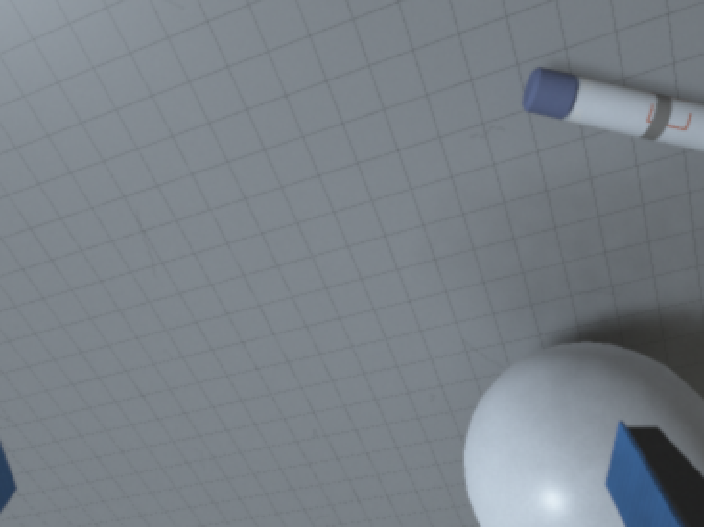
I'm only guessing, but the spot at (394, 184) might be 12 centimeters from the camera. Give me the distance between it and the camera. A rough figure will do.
I'd estimate 16 centimeters.
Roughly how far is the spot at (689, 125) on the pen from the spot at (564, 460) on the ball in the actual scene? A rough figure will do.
About 8 centimeters.
